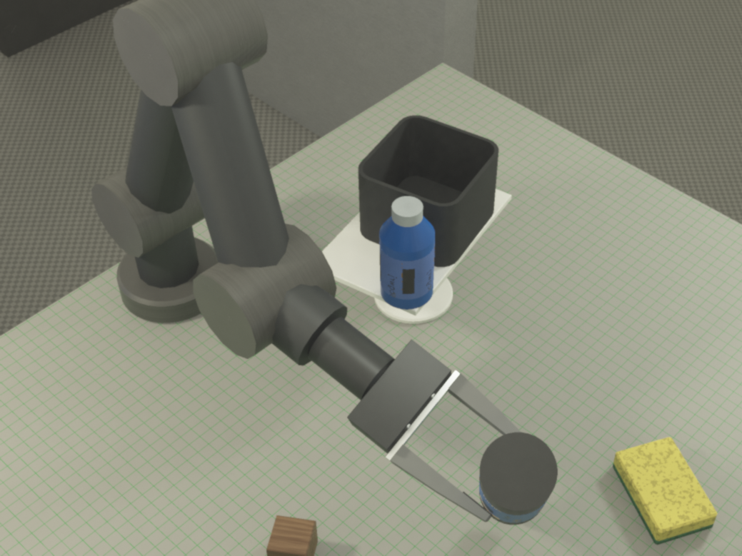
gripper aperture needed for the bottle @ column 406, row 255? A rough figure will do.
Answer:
5 cm.
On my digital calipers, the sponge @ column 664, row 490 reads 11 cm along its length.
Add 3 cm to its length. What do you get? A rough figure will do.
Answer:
14 cm.
